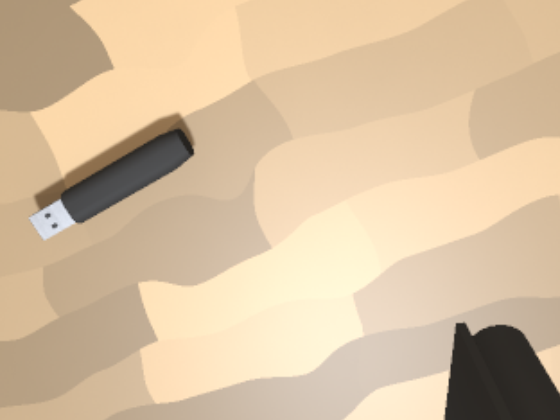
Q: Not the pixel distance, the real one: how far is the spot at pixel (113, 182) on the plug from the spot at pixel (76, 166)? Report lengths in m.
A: Approx. 0.018 meters
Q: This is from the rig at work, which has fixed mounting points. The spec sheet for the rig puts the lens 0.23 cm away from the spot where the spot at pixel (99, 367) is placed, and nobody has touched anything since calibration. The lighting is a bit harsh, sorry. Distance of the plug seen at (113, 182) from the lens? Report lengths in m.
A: Approx. 0.206 meters
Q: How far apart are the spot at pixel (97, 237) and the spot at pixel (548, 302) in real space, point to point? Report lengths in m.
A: Approx. 0.137 meters
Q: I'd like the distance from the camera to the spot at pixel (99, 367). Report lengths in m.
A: About 0.234 meters, going by the photo. Is 0.23 cm a typo?
